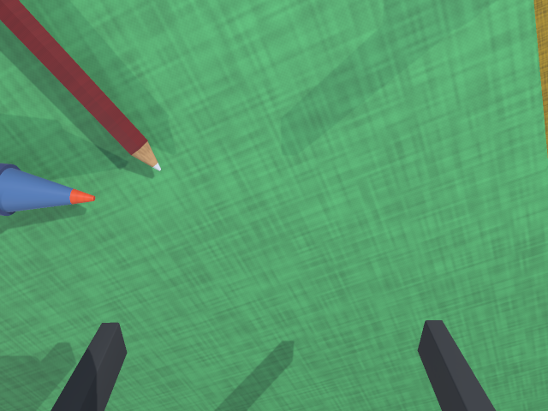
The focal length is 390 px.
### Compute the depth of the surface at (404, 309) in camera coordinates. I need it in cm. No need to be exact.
18

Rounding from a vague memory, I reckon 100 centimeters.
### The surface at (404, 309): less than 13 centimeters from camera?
no

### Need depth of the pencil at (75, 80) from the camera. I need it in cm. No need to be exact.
12

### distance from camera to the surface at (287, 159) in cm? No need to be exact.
14

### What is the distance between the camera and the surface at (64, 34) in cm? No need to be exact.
12

